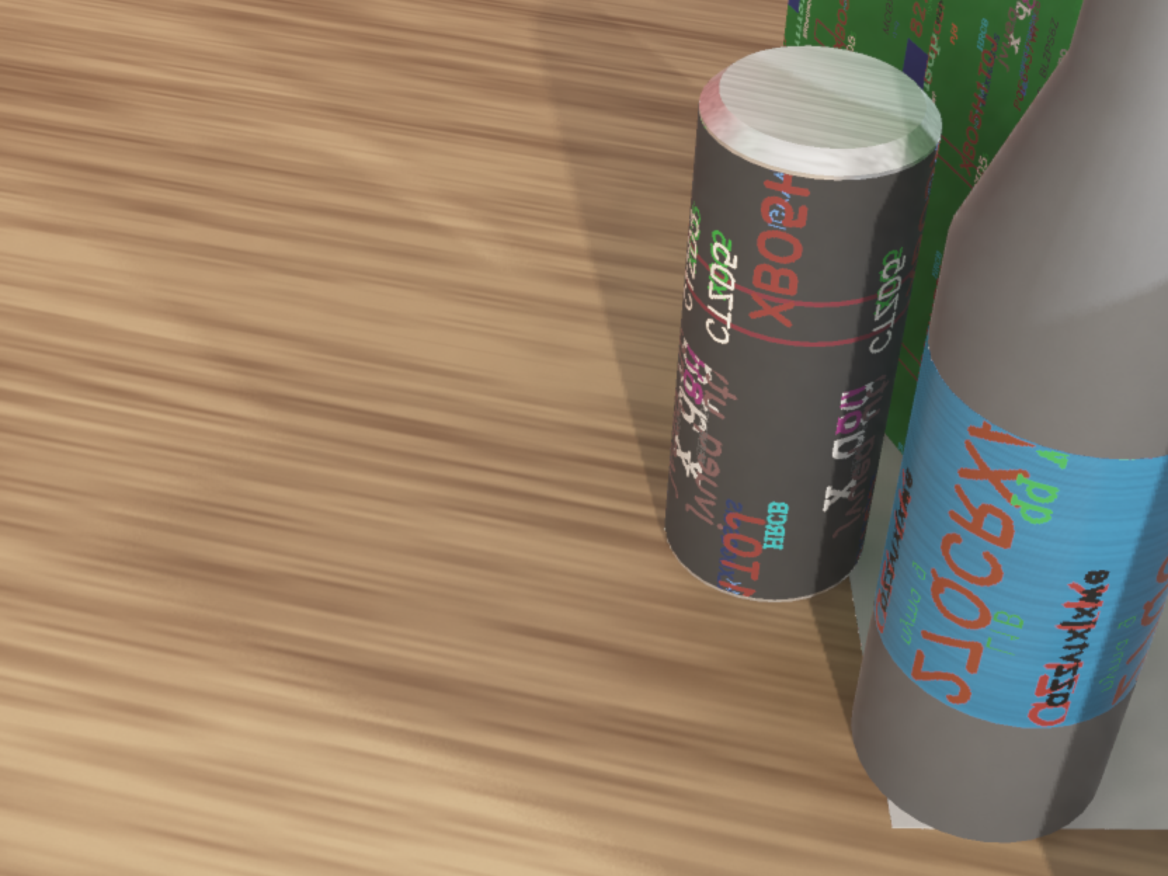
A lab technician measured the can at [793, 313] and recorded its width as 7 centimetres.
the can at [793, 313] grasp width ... 7 centimetres
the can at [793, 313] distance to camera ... 49.2 centimetres
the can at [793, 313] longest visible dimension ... 18.8 centimetres
